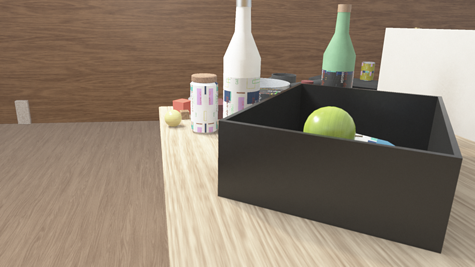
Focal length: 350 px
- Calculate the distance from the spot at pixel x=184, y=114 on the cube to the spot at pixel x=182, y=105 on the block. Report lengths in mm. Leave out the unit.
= 45
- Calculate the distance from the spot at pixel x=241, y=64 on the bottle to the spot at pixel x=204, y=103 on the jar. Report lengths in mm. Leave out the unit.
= 160
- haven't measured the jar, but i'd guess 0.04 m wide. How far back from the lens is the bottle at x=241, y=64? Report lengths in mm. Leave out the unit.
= 688
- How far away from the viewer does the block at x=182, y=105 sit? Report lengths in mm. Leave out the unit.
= 983
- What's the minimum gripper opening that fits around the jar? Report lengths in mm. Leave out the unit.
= 62
